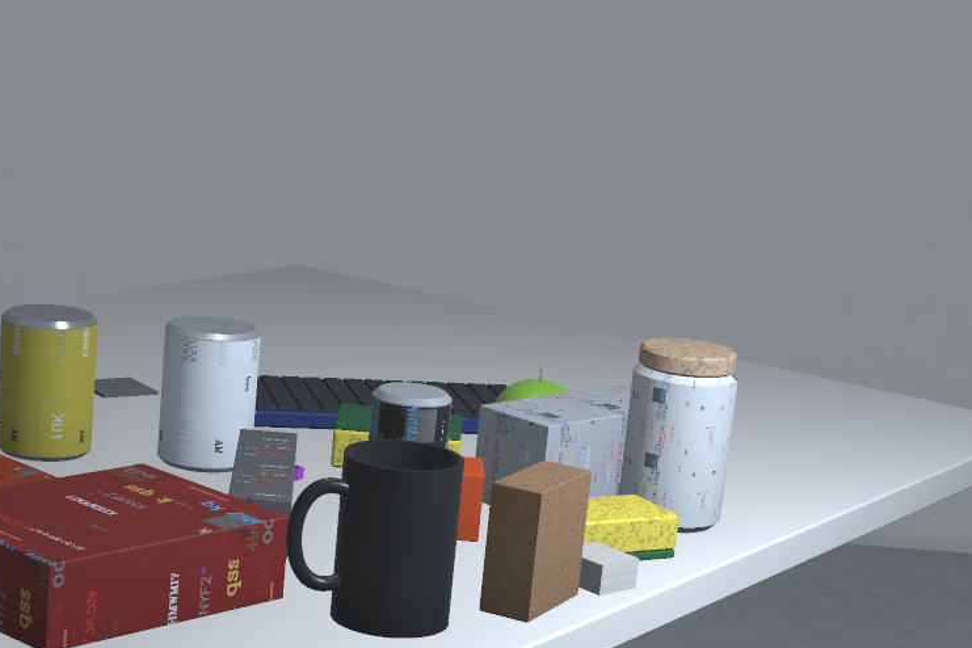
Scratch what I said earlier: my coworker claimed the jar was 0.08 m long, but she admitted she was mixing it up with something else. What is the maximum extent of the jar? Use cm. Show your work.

Depth ≈ 175.1 cm
Endpoints: (668, 509), (689, 340)
Size in pixels = √((689 - 668)² + (509 - 340)²) = 170 px
Focal length ≈ 2330 px
Actual size = depth × size in pixels / focal length = 175.1 × 170 / 2330 = 12.8 cm
